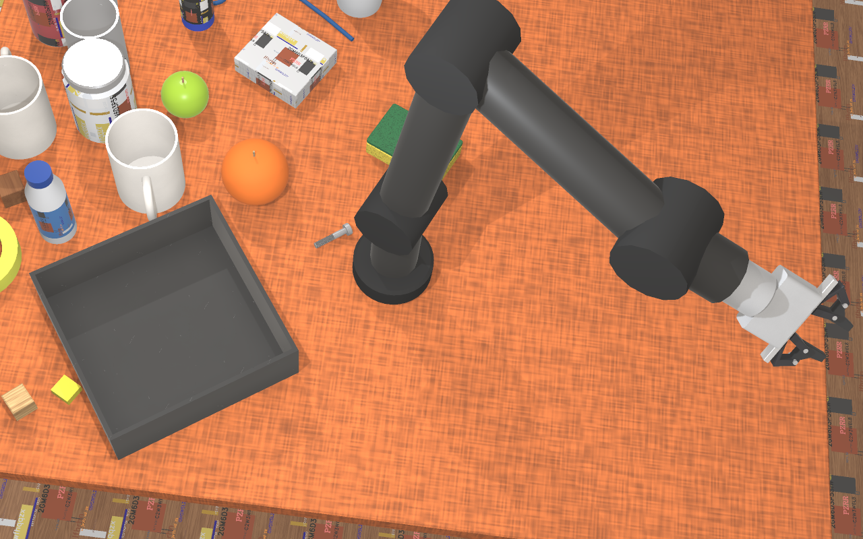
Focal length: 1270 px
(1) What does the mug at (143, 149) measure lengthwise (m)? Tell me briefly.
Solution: Around 0.13 meters long.
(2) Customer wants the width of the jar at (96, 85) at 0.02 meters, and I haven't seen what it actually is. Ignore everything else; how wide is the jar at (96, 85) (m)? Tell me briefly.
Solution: That'd be about 0.08 meters.
